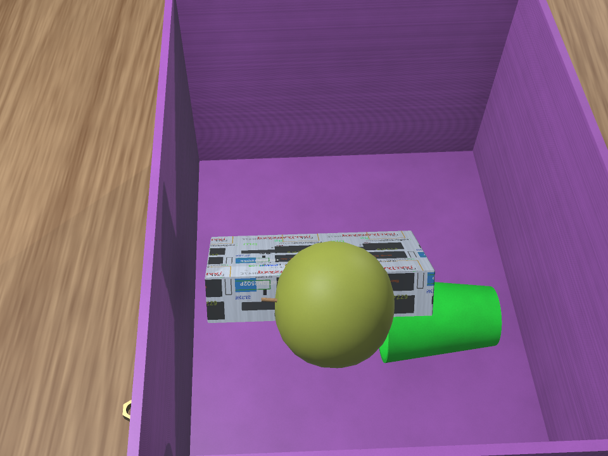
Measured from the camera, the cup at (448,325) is 0.589m away.
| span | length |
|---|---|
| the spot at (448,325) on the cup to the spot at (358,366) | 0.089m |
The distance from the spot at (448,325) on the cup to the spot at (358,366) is 0.089m.
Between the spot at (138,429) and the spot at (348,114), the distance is 0.432m.
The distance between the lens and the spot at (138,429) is 0.368m.
